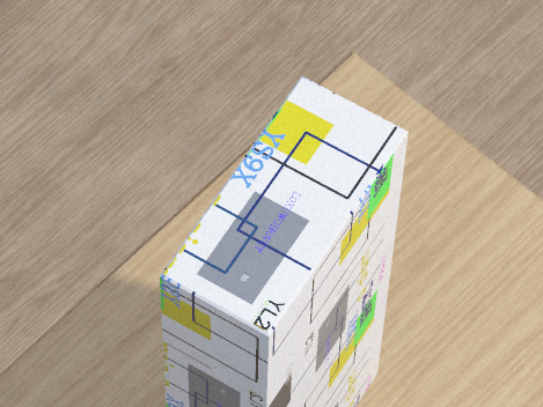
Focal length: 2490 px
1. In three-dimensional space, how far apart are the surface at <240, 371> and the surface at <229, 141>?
around 48.7 inches
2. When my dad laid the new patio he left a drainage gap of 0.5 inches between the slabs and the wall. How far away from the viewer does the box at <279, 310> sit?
around 29.4 inches
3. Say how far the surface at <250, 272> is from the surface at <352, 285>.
around 2.8 inches
